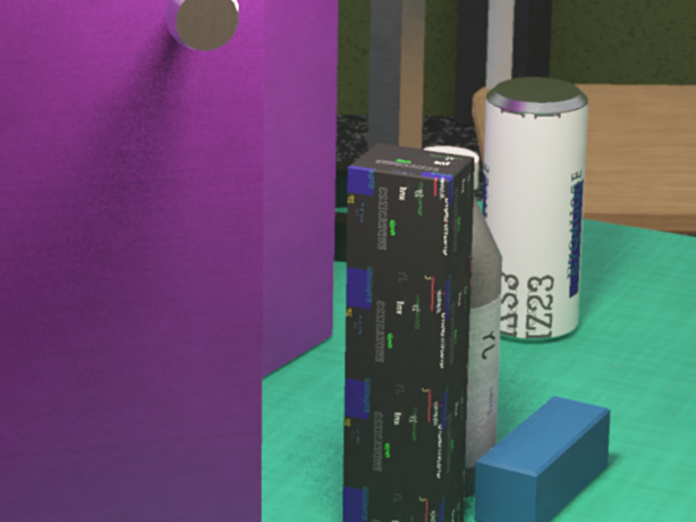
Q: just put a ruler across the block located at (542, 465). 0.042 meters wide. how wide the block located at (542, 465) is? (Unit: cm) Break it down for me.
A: Actual size = 4.2 cm (your figure)
No estimate is needed, so the answer is 4.2 cm.
